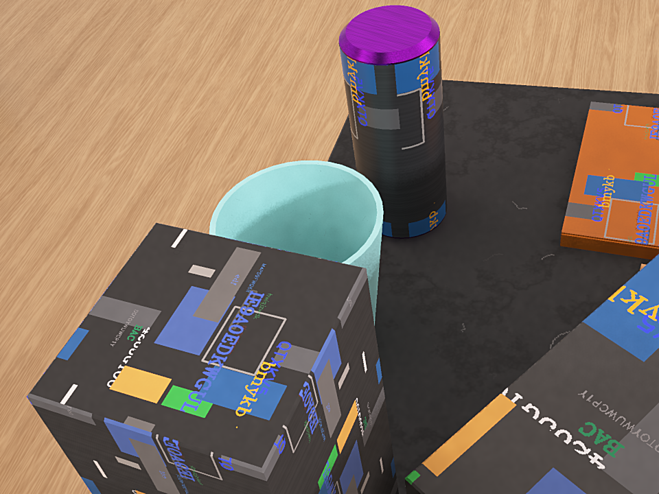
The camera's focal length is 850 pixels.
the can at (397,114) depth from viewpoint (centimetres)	45
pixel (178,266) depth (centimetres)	25.8
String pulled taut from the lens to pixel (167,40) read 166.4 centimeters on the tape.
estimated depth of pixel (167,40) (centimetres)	166.4
